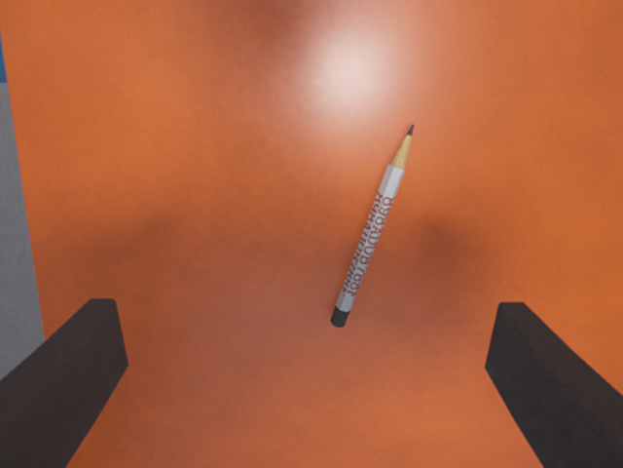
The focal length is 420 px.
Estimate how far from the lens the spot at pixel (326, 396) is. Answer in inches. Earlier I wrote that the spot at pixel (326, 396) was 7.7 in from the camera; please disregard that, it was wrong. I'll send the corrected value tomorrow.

Approximately 10.5 in

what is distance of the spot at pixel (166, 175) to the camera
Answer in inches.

Approximately 8.4 in

